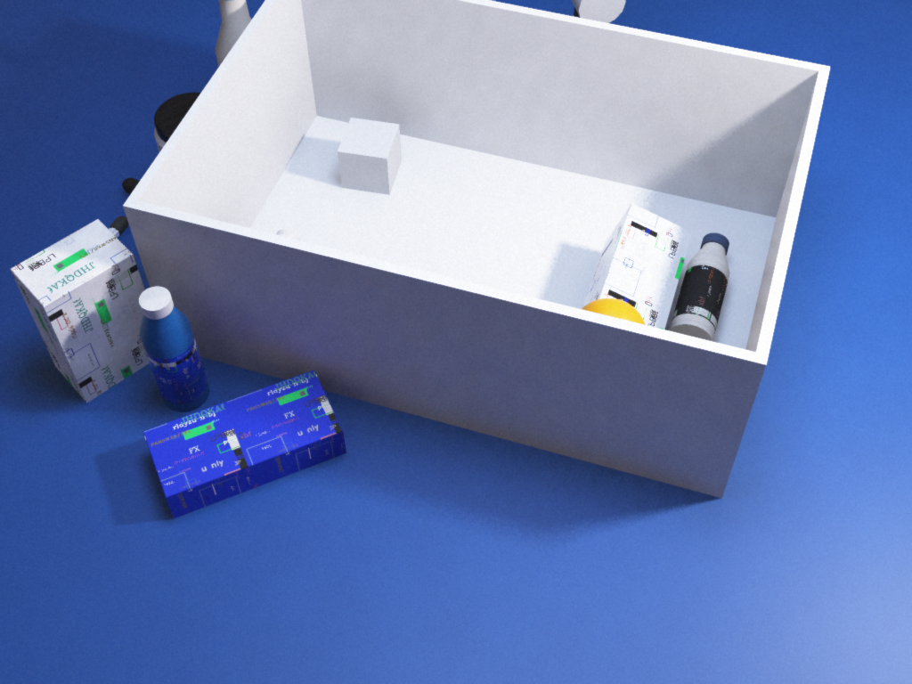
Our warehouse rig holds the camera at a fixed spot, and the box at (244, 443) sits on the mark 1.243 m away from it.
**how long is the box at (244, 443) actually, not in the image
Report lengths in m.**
0.192

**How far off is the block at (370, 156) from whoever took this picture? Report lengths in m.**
1.473

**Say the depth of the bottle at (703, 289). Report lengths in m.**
1.352

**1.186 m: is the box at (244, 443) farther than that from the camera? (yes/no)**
yes

